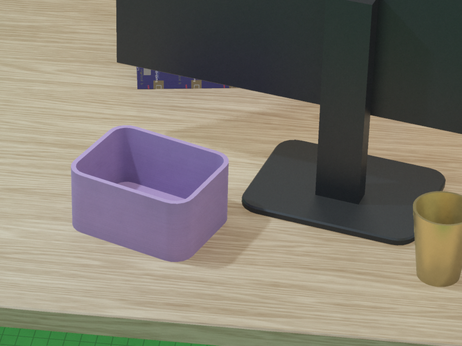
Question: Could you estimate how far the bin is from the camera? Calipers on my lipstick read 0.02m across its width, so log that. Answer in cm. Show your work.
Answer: True span ≈ 19.6 cm
Edge pixels: (71, 169), (226, 216)
Span in the image = sqrt((226 - 71)^2 + (216 - 169)^2) = 162 px
Focal length ≈ 1930 px
Distance from the camera = focal length * true span / span in the image = 1930 * 19.6 / 162 = 233.5 cm
